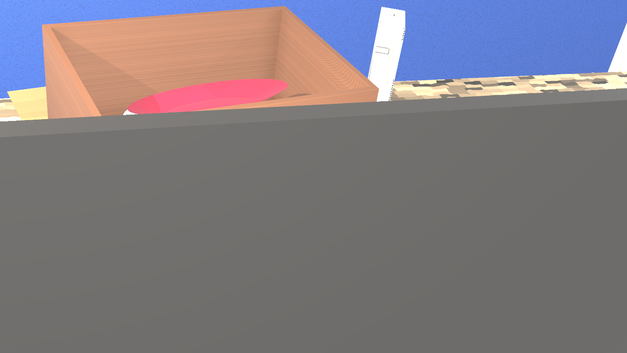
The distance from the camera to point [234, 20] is 1269 mm.
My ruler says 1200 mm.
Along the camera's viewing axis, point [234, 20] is 1200 mm out.
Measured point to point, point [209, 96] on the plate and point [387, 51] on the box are 288 mm apart.
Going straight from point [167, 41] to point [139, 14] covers 369 mm.
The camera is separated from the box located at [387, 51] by 1220 mm.
